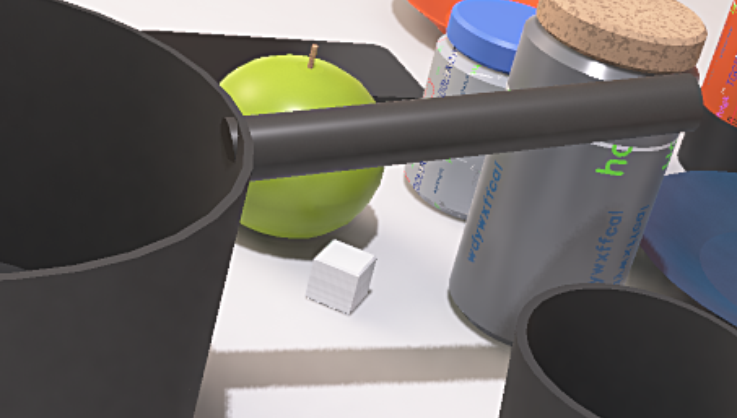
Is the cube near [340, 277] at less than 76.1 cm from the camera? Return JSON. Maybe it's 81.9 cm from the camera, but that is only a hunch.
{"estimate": true}

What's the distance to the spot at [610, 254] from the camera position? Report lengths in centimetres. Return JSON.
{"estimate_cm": 57.3}

